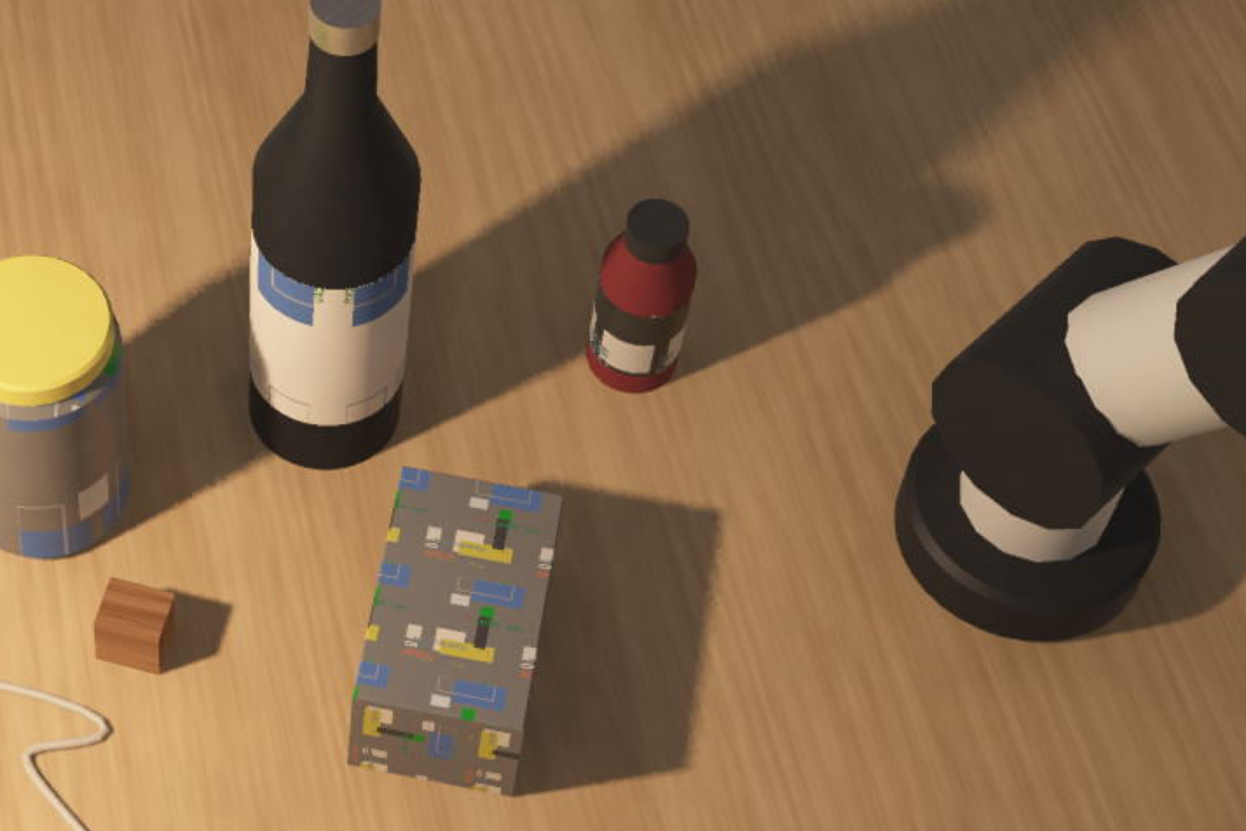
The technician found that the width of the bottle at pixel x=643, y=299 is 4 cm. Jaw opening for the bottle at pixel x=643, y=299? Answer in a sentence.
That's given as 4 cm.
